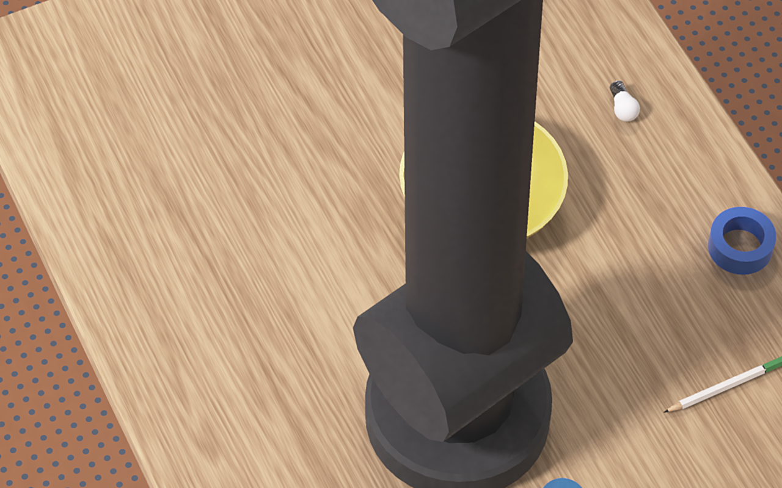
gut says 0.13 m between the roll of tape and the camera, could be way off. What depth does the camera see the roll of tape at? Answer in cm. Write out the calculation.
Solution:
Real size ≈ 4.9 cm
Endpoints: (710, 232), (773, 248)
Apparent size = √((773 − 710)² + (248 − 232)²) = 65 px
Focal length ≈ 2300 px
Depth = focal length × real size ÷ apparent size = 2300 × 4.9 ÷ 65 = 173.4 cm
